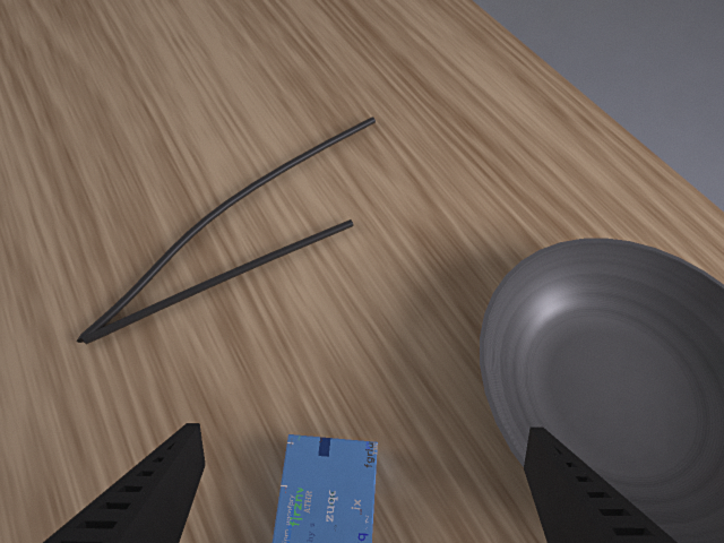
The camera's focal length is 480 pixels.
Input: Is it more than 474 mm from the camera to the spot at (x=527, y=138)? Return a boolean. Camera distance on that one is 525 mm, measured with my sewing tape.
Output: True.
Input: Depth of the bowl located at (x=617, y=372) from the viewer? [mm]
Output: Depth: 387 mm.
